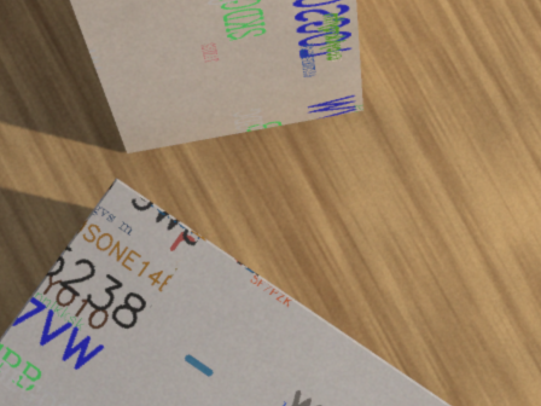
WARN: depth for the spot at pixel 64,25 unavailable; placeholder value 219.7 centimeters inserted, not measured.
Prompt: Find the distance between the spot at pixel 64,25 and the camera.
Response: 106.6 centimeters

